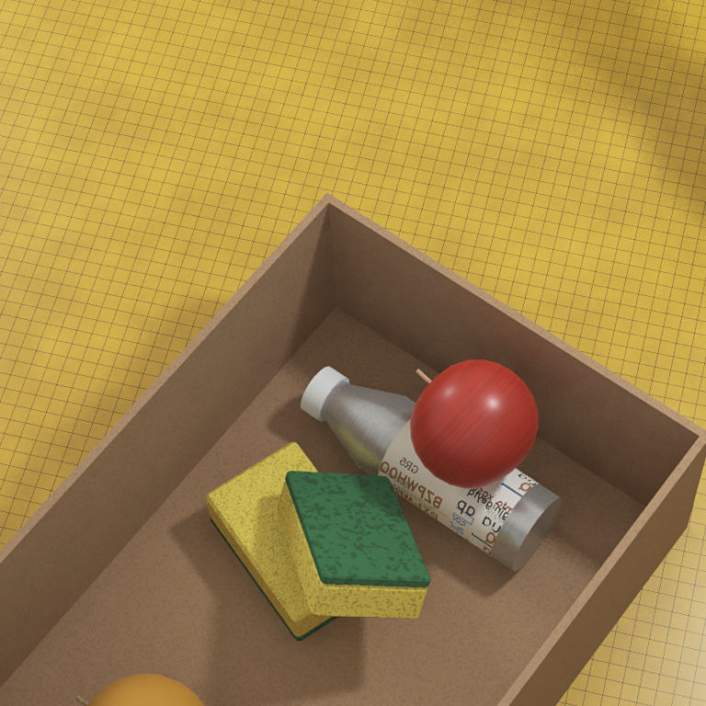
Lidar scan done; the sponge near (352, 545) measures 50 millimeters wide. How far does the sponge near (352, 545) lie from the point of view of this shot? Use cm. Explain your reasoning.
Physical size ≈ 5.0 cm (given)
Edges: (295, 563), (408, 525)
Size in pixels = √((408 - 295)² + (563 - 525)²) = 119 px
Focal length ≈ 2090 px
Depth = focal length · physical size / size in pixels = 2090 · 5.0 / 119 = 87.8 cm
